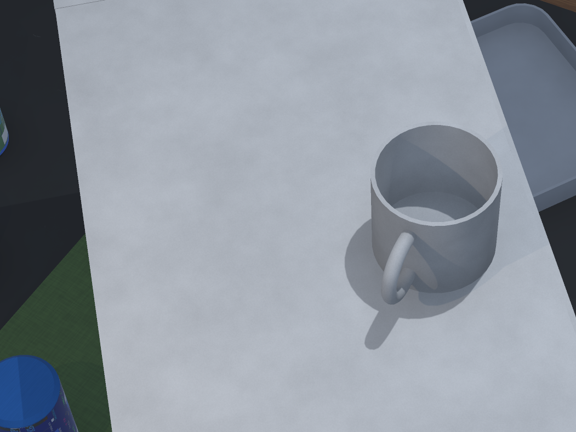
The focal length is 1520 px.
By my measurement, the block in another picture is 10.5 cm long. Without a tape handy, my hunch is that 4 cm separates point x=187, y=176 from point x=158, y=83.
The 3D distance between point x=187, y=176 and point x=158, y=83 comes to 9.2 cm.
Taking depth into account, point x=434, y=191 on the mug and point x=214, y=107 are 17.8 cm apart.
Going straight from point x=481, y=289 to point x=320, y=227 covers 11.9 cm.
